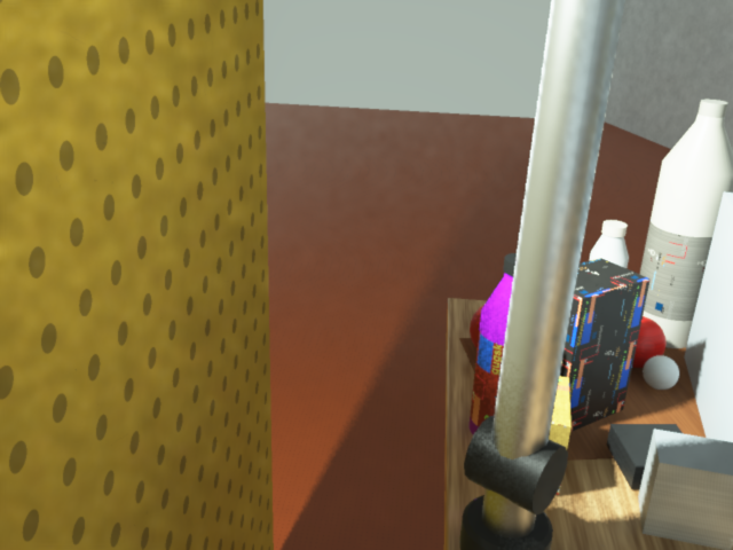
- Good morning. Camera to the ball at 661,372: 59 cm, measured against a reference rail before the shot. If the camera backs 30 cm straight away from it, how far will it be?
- 89 cm
